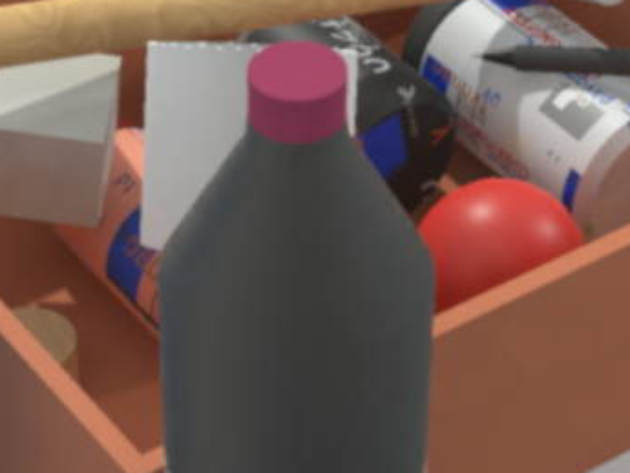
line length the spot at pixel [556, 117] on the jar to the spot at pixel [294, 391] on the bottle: 38.9 centimetres
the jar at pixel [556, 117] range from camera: 114.3 centimetres
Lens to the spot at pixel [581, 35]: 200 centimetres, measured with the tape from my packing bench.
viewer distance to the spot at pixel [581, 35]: 200 centimetres
